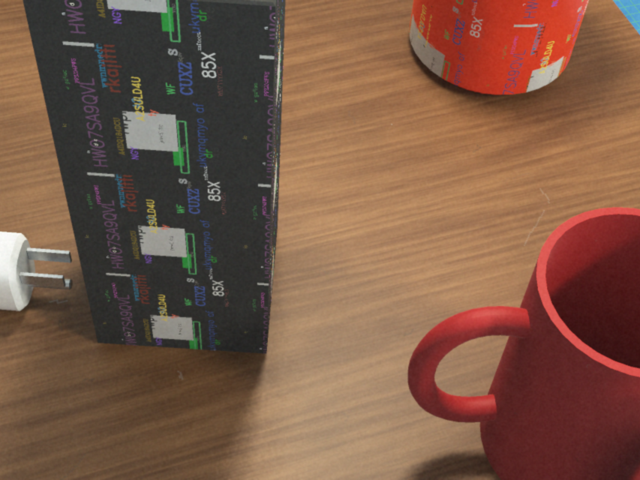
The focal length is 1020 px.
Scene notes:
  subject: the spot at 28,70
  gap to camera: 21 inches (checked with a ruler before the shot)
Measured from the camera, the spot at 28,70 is 21 inches away.
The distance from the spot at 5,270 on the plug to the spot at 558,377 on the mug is 8.8 inches.
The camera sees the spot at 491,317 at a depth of 13.5 inches.
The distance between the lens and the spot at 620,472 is 14.5 inches.
